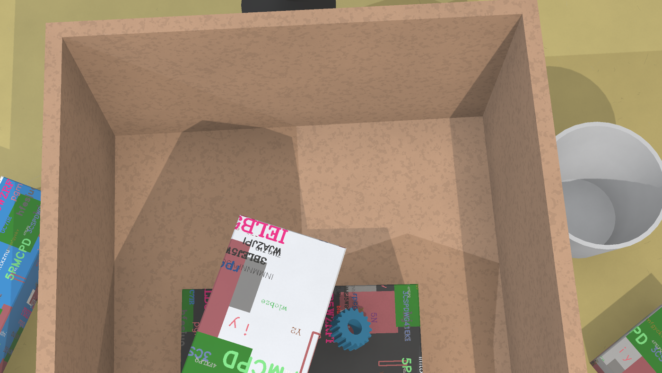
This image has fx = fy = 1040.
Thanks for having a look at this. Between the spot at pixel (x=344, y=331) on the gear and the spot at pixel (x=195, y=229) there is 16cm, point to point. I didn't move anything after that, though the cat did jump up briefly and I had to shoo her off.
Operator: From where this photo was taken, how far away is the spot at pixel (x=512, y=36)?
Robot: 65cm.
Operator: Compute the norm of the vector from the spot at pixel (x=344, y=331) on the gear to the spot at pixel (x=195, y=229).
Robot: 16cm
